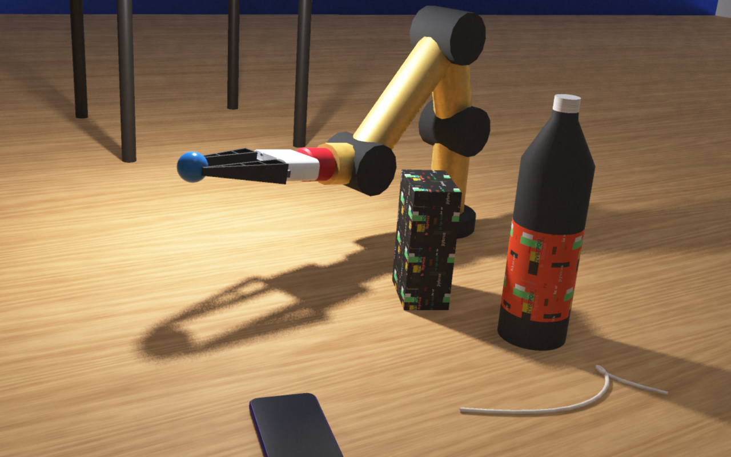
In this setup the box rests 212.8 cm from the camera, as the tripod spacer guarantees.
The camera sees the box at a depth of 212.8 cm.
